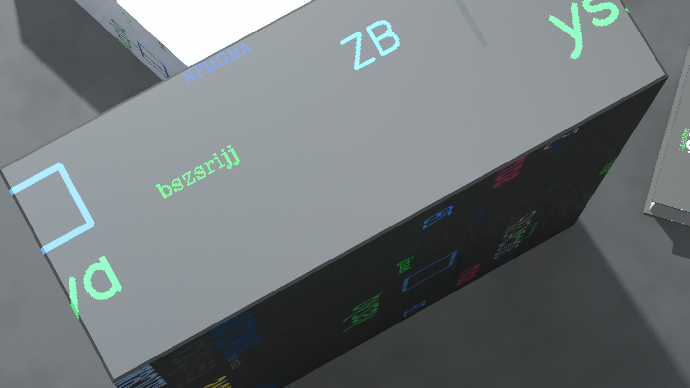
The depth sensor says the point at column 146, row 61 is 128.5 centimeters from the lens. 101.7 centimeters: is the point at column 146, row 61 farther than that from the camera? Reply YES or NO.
YES

